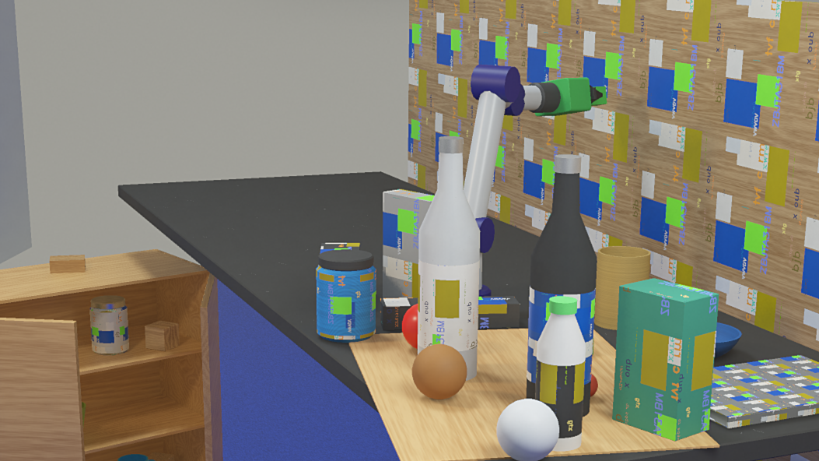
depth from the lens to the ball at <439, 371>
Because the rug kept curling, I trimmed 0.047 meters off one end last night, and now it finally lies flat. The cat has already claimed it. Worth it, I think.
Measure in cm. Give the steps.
Actual size: about 6.5 cm
Edges: (412, 371), (467, 371)
Size in pixels = 467 - 412 = 55 px
Focal length: about 1360 px
Distance from the camera = focal length * actual size / size in pixels = 1360 * 6.5 / 55 = 160.7 cm
